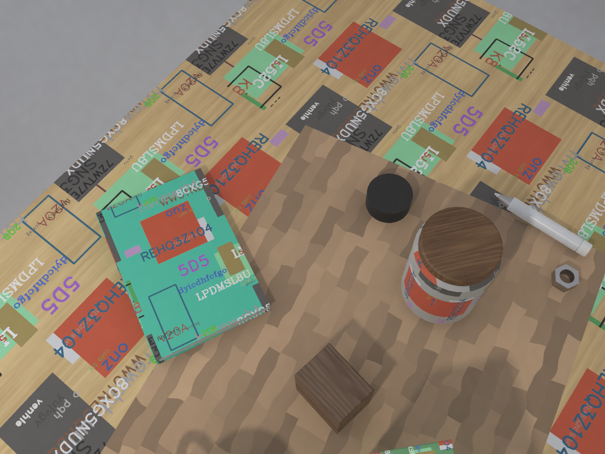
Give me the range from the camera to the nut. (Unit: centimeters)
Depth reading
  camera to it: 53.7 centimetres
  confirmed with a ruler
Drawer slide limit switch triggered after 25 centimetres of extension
53.7 centimetres
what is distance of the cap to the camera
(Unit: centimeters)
55.6 centimetres
